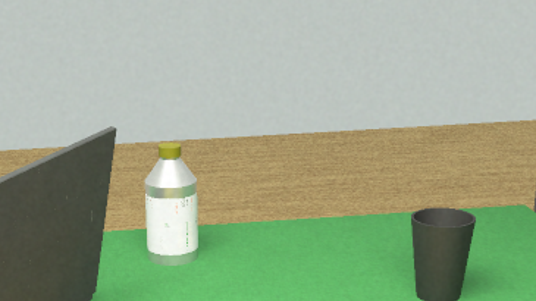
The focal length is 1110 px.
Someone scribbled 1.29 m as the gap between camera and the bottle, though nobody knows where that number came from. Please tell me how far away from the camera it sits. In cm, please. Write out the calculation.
Physical span ≈ 6.6 cm
Endpoints: (146, 204), (196, 204)
Span in pixels = 196 − 146 = 50 px
Distance from the camera = focal length × physical span / span in pixels = 1110 × 6.6 / 50 = 146.5 cm
